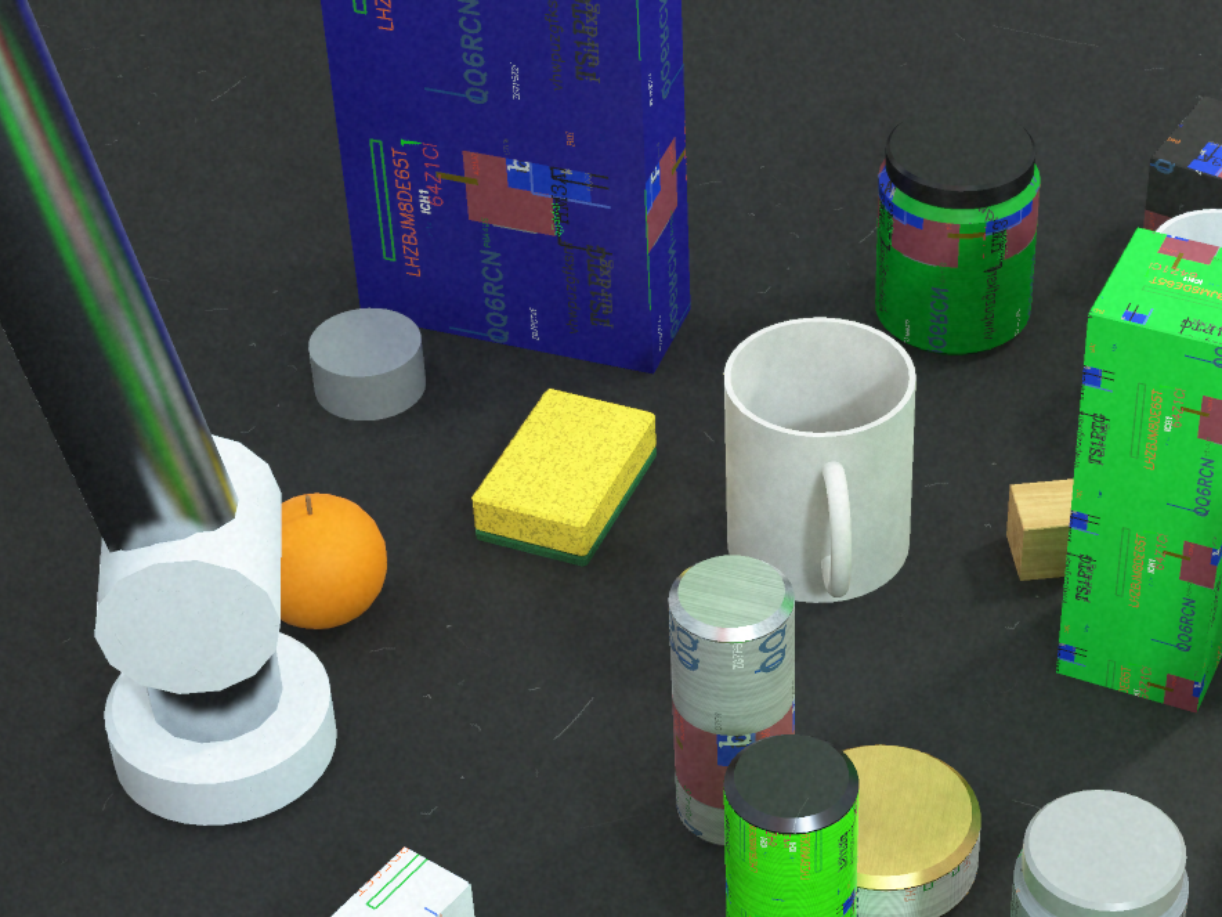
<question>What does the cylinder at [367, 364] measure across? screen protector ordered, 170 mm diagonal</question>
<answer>about 57 mm</answer>
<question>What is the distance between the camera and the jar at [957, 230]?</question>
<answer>about 1433 mm</answer>
